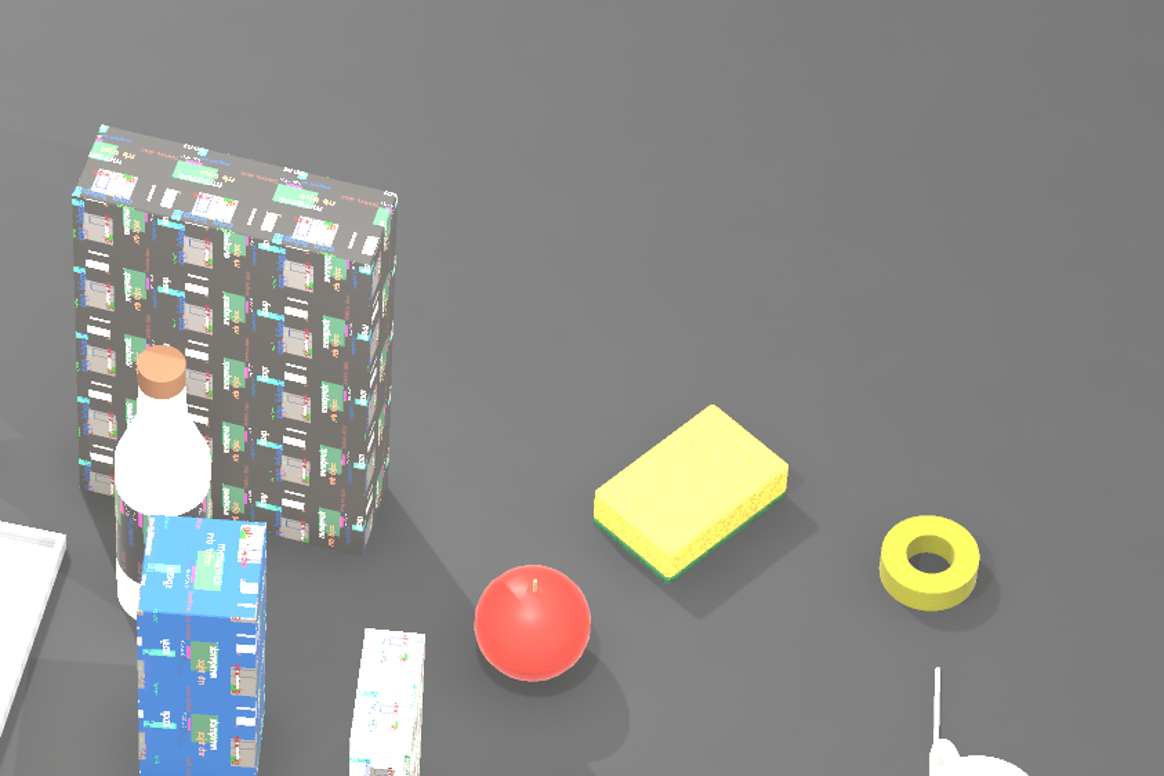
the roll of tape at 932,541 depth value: 428cm
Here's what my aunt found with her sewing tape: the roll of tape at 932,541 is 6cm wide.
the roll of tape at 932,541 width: 6cm
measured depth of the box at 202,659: 388cm
